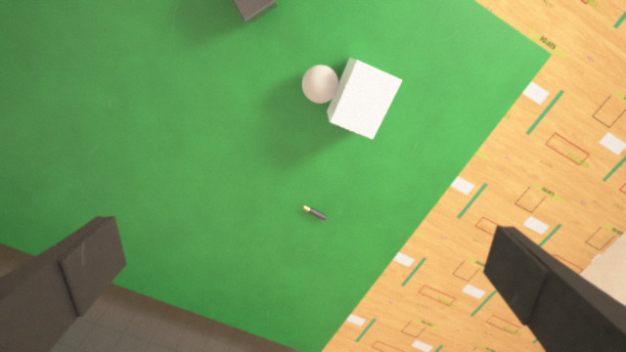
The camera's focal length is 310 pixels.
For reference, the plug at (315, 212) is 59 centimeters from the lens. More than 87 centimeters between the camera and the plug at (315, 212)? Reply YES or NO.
NO
